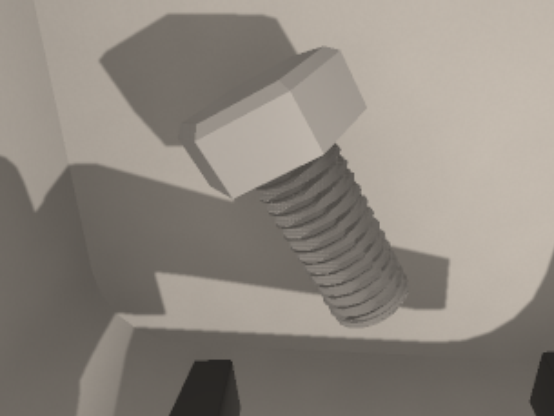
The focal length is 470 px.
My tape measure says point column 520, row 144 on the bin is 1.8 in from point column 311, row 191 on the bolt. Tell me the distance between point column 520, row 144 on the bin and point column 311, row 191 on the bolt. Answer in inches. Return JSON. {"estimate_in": 1.8}
